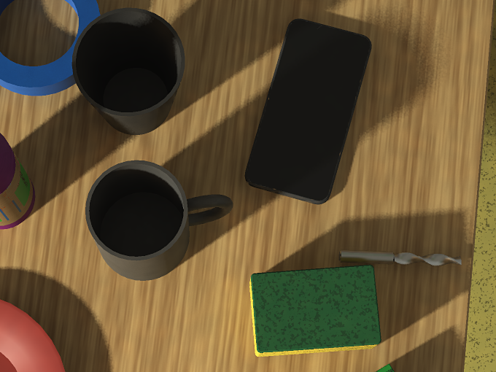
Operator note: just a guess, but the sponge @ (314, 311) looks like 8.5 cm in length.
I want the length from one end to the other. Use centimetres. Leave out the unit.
10

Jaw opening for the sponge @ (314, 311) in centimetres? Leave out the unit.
6.6

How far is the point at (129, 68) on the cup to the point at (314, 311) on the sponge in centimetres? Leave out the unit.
26.6

